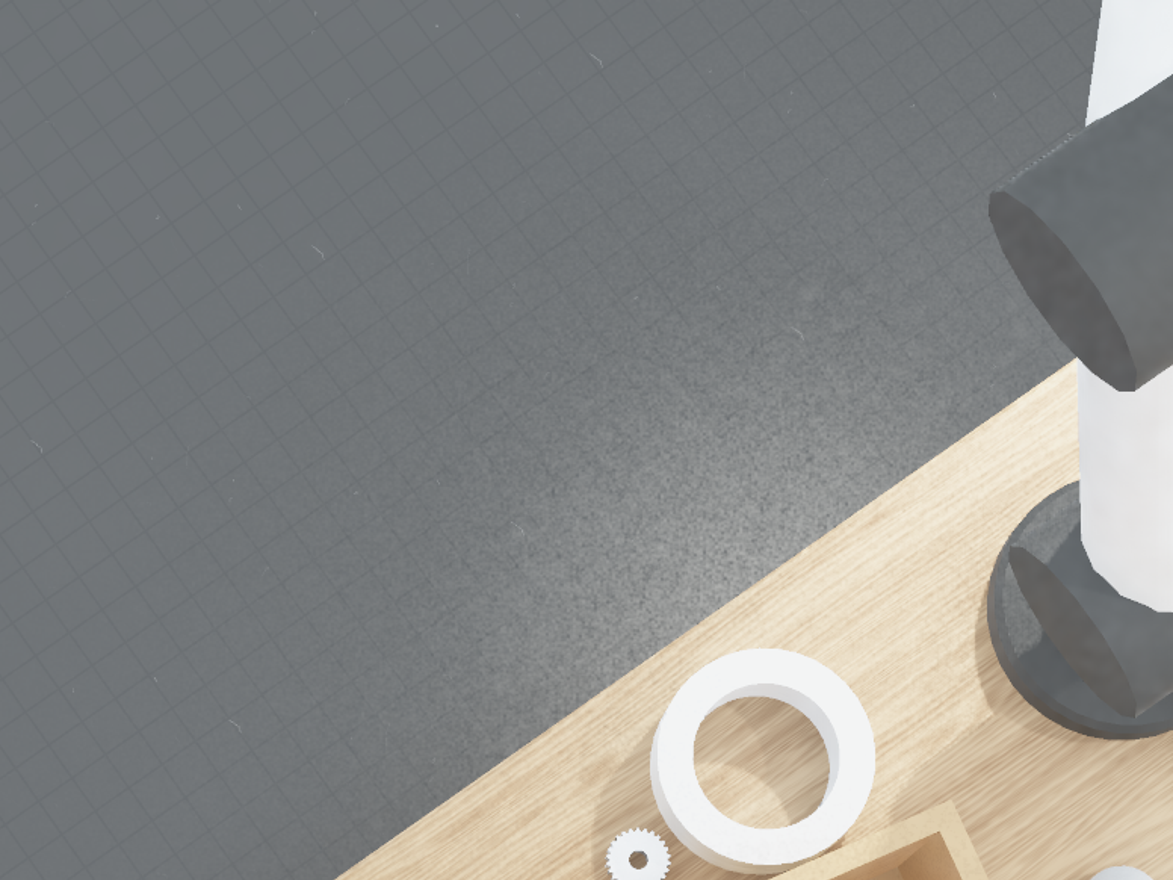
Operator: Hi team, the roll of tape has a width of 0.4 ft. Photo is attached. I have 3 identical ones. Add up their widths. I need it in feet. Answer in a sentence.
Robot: Going by the figure you gave, it's 1.2 ft.
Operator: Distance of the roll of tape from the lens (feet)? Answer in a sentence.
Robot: Along the camera's viewing axis, the roll of tape is 9.2 ft out.
